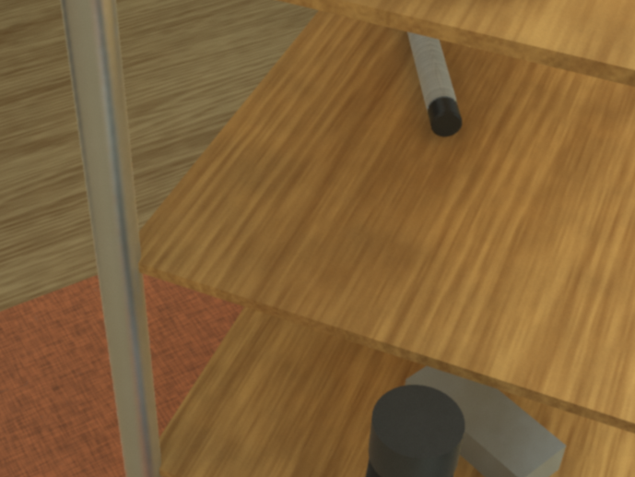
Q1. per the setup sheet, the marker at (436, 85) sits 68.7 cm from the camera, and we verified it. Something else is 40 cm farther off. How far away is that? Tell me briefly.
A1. Going by the figure you gave, it's 108.7 cm.

